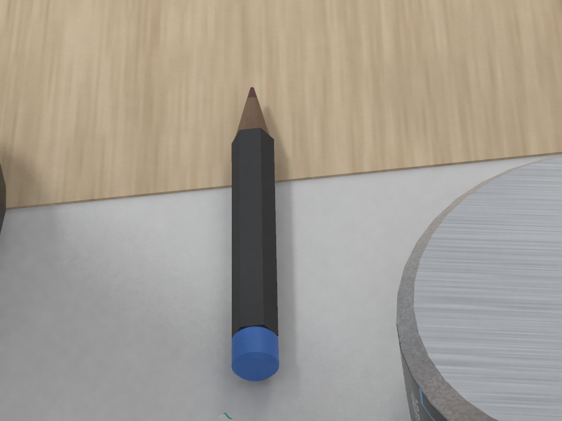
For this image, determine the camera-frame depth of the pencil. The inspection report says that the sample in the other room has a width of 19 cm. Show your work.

Physical size ≈ 1.1 cm
Edges: (232, 234), (275, 234)
Size in pixels = 275 - 232 = 43 px
Focal length ≈ 1780 px
Distance = focal length · physical size / size in pixels = 1780 · 1.1 / 43 = 45.5 cm
